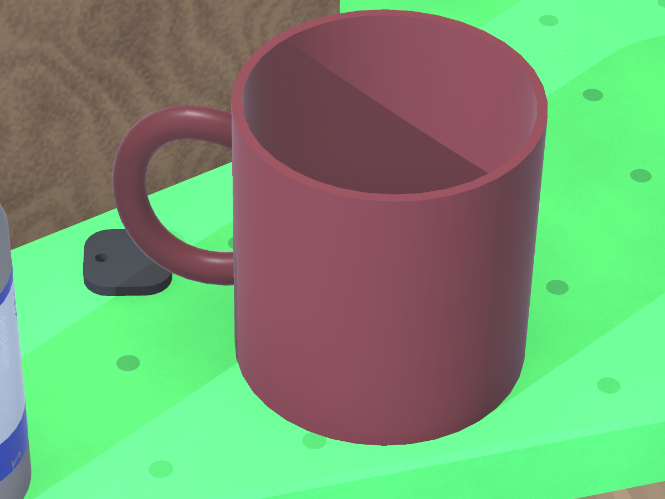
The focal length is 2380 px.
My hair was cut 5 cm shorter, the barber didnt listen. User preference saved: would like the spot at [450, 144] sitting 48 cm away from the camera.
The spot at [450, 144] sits 72 cm from the camera.
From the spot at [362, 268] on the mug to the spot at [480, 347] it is 5 cm.
